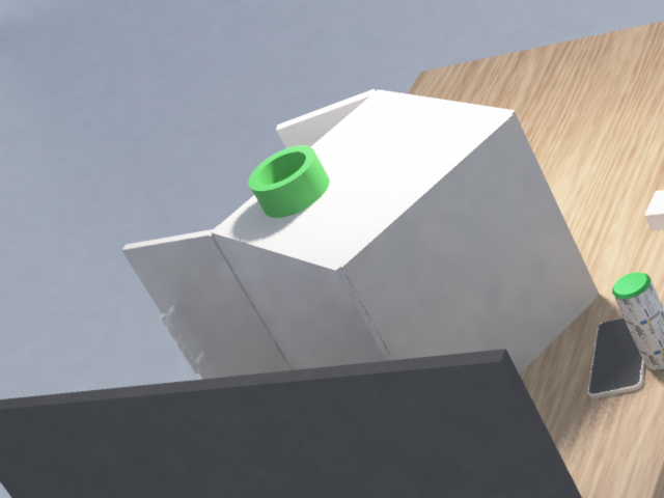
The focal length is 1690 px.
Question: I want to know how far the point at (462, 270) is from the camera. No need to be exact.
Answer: 2.3 metres.

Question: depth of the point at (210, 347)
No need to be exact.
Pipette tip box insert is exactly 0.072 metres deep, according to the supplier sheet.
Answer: 2.6 metres.

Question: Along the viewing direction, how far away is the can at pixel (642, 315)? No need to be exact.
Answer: 2.2 metres.

